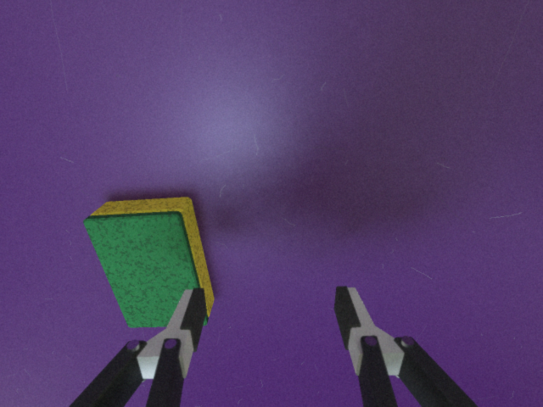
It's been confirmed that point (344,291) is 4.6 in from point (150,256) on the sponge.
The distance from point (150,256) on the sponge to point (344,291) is 4.6 in.
